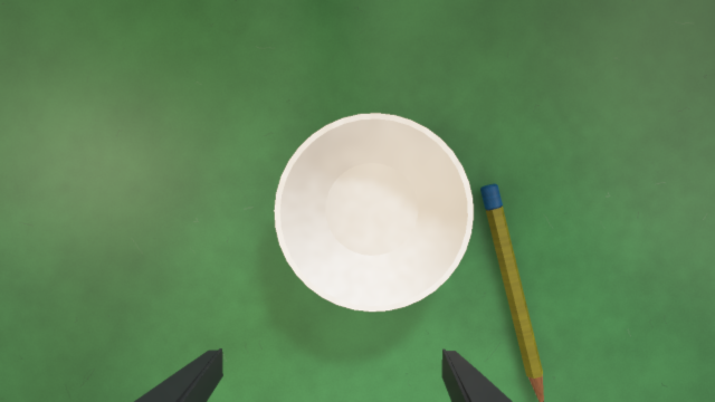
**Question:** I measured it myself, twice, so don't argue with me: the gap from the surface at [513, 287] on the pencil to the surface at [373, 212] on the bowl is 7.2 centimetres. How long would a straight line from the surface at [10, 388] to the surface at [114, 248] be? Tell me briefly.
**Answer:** I get 8.4 centimetres.

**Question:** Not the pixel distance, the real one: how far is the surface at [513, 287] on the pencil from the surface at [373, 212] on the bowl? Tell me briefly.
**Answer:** It comes to 7.2 centimetres.

